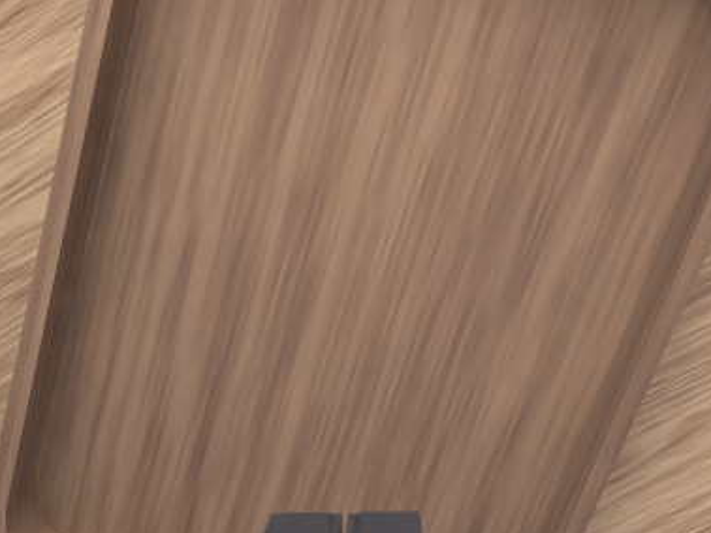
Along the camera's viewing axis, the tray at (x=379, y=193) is 10.1in out.
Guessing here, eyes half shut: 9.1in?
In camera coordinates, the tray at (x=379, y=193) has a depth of 10.1in.
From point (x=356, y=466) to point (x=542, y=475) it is 2.4in.
